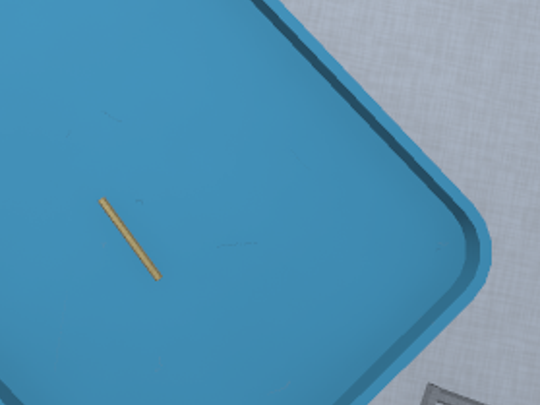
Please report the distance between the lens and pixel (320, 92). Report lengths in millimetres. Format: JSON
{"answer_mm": 237}

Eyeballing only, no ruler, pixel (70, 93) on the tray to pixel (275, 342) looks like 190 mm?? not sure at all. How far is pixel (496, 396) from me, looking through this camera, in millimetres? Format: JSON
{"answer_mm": 250}

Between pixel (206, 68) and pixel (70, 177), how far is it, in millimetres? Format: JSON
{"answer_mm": 71}

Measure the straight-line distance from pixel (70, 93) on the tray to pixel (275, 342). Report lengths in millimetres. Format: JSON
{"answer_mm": 130}

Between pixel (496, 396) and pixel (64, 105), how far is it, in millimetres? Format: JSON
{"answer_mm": 214}

